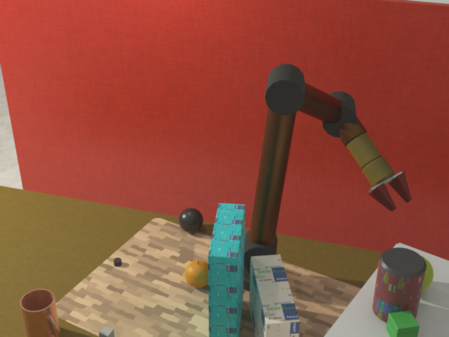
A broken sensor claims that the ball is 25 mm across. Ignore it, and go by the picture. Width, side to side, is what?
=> approximately 65 mm
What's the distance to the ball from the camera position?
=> approximately 1777 mm
